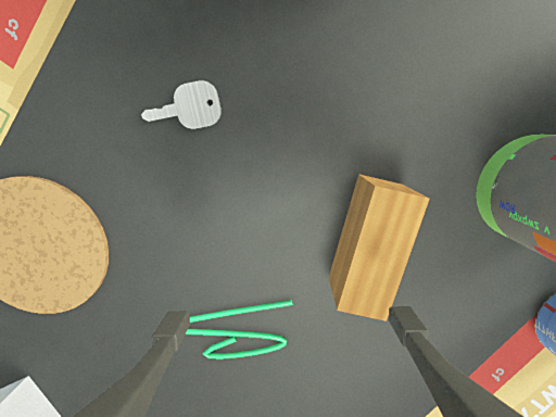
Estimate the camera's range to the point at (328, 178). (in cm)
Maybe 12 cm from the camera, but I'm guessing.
20.8 centimetres
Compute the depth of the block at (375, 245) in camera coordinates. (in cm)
17.6 centimetres
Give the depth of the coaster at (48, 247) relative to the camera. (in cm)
21.9 centimetres
